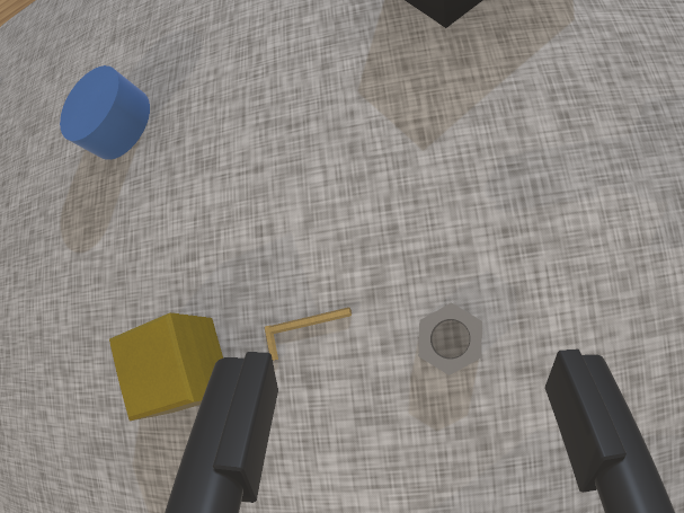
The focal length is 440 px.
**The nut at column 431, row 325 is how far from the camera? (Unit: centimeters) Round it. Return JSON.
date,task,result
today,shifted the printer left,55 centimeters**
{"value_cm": 13}

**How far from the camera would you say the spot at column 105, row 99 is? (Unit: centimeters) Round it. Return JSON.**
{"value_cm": 17}

